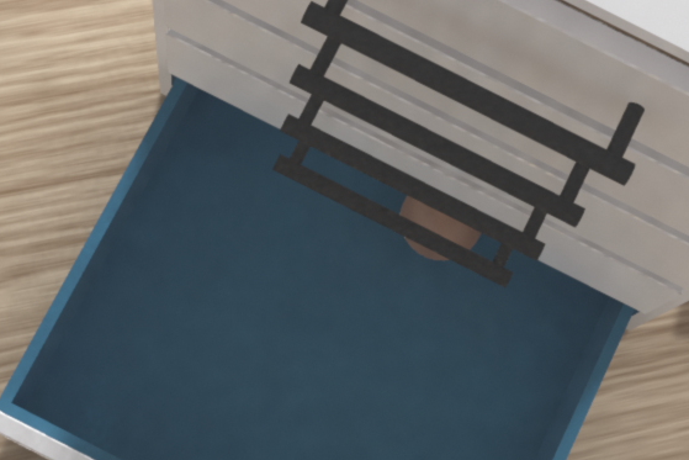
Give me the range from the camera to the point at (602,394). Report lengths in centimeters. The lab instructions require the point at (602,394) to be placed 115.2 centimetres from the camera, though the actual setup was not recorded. 107.5
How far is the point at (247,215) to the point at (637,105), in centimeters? 43.5
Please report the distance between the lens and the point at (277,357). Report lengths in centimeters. 104.7
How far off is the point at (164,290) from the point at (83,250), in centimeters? 8.1
